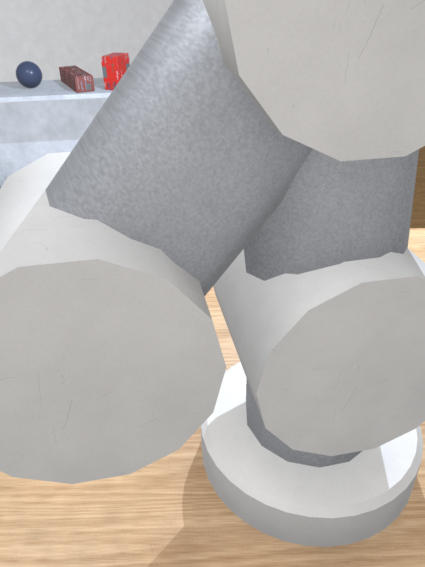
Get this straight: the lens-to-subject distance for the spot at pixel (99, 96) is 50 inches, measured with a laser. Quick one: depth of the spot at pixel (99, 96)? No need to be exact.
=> 50 inches
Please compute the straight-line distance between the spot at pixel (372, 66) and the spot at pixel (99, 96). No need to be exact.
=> 49 inches
